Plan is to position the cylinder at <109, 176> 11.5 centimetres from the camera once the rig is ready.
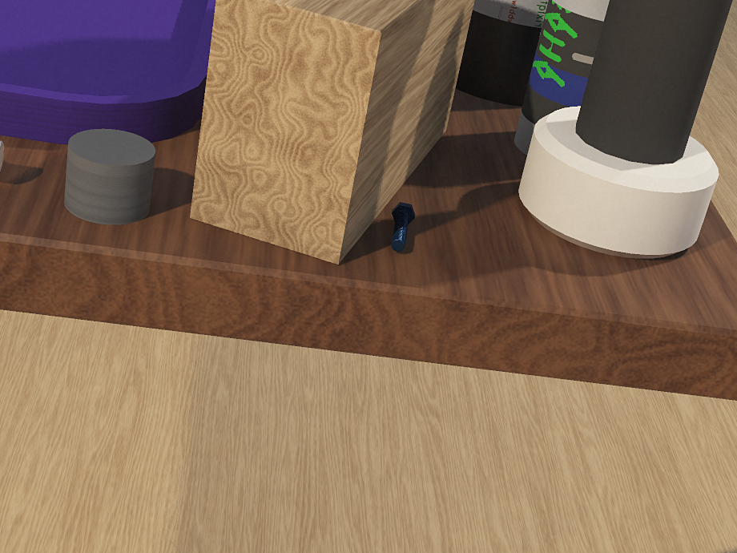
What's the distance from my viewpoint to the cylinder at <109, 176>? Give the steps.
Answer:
Real span ≈ 2.9 cm
Endpoints: (67, 172), (151, 181)
Apparent span = √((151 − 67)² + (181 − 172)²) = 84 px
Focal length ≈ 1300 px
Depth = focal length × real span / apparent span = 1300 × 2.9 / 84 = 44.9 cm
